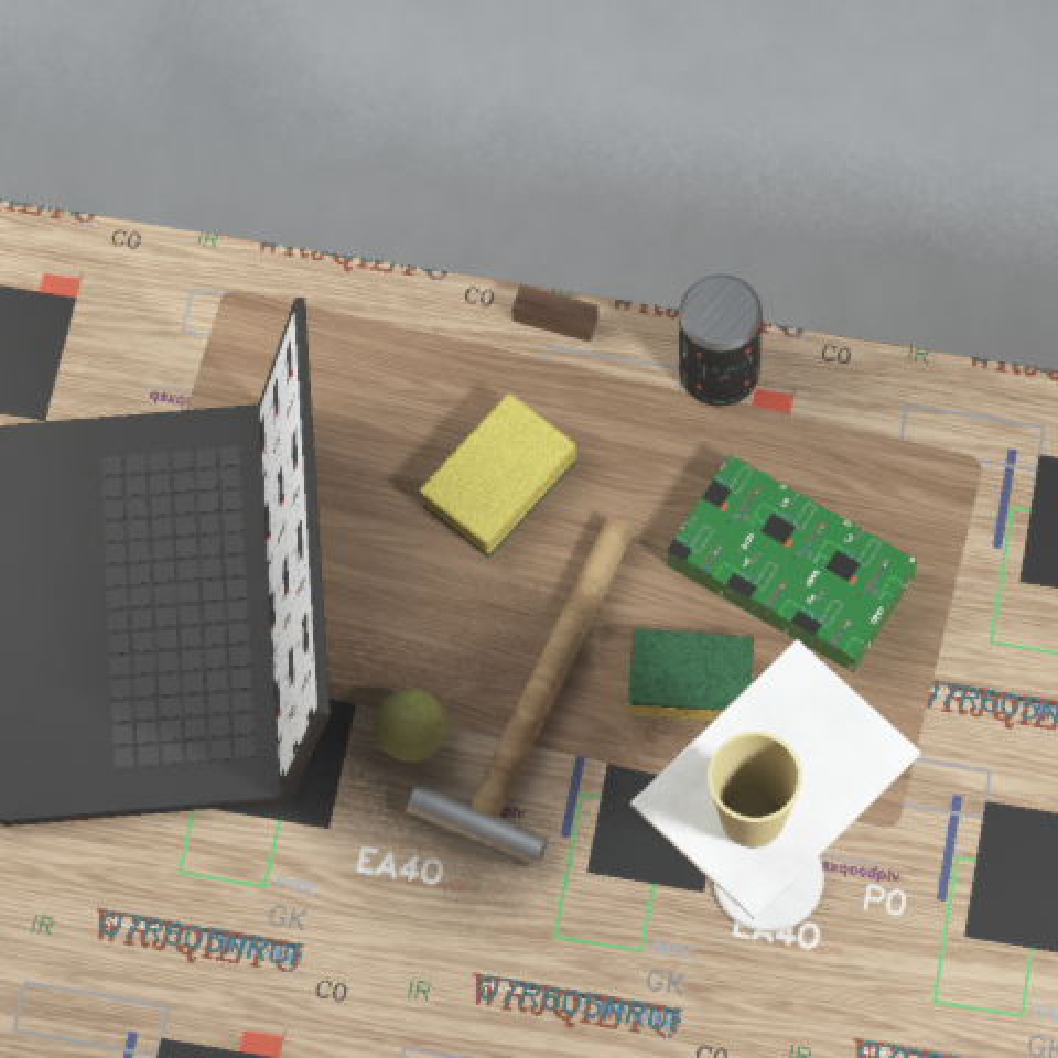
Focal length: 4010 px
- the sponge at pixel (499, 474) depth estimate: 3.21 m.
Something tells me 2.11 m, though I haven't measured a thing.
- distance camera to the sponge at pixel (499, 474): 3.21 m.
